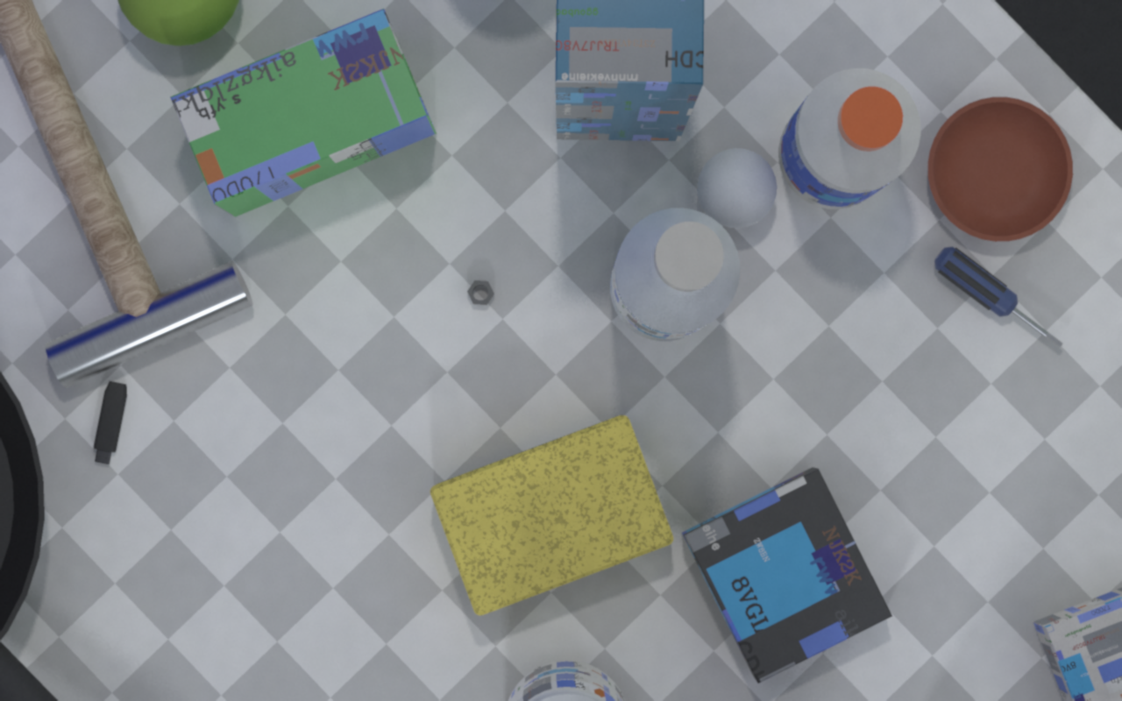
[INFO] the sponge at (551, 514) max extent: 11.2 centimetres
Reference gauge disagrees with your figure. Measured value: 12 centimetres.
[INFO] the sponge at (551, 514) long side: 12 centimetres
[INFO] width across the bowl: 8.4 centimetres
